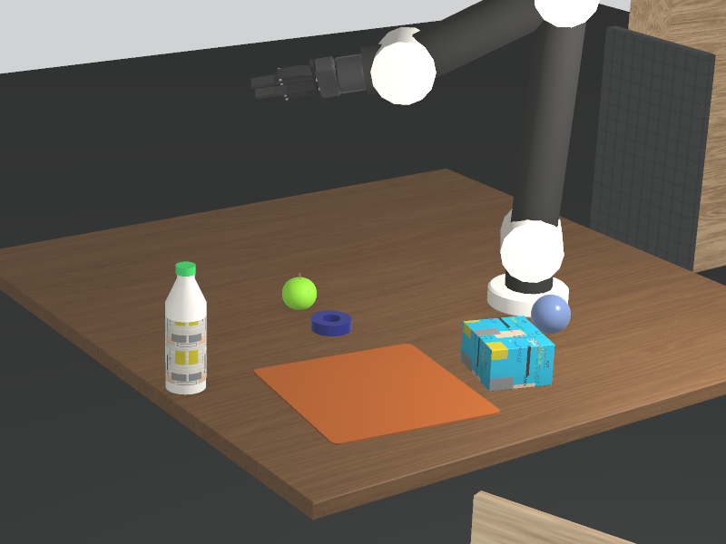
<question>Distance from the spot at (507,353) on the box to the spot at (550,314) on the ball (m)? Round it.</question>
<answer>0.2m</answer>
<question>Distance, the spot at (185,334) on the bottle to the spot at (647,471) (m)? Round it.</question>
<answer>1.6m</answer>
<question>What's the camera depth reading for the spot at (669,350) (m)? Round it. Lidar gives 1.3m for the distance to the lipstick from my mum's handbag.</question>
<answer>2.9m</answer>
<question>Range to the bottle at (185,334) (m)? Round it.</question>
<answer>2.6m</answer>
